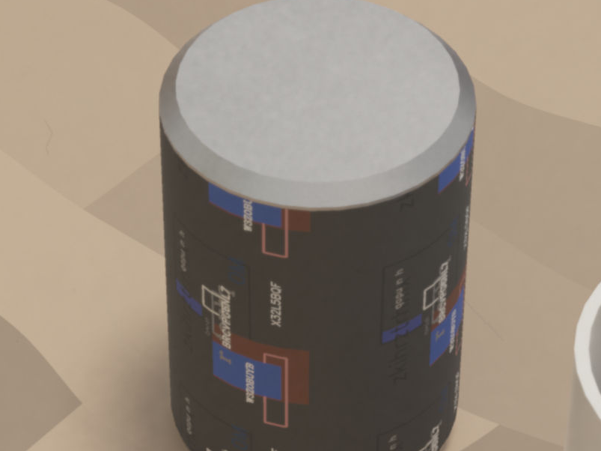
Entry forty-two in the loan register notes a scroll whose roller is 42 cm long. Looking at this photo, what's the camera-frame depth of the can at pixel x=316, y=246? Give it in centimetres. 65.3 cm
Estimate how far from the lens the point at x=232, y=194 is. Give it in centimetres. 64.9 cm
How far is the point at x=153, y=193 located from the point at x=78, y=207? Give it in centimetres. 2.2 cm
